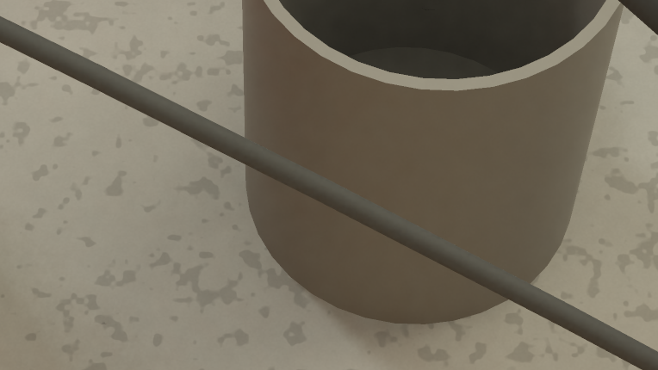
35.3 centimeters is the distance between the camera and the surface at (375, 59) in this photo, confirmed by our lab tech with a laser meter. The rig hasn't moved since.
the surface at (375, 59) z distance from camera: 35.3 centimeters
